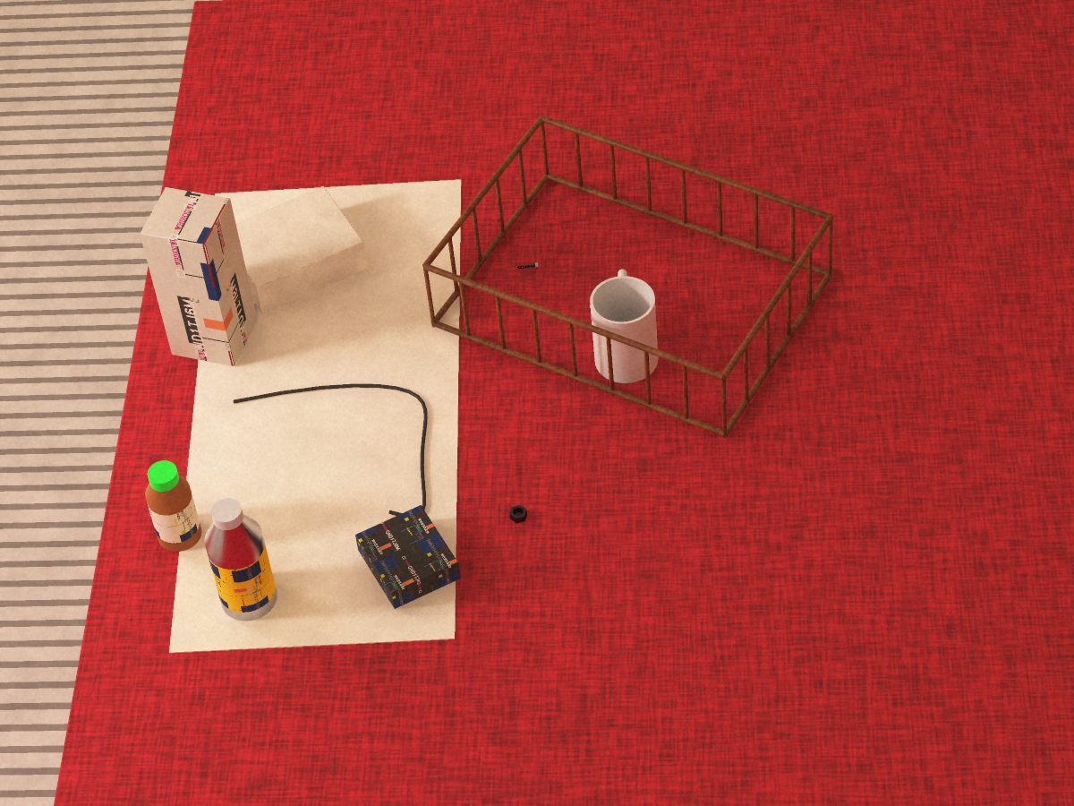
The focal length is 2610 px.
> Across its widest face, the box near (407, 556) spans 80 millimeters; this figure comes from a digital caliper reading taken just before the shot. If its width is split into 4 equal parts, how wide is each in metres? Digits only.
0.02
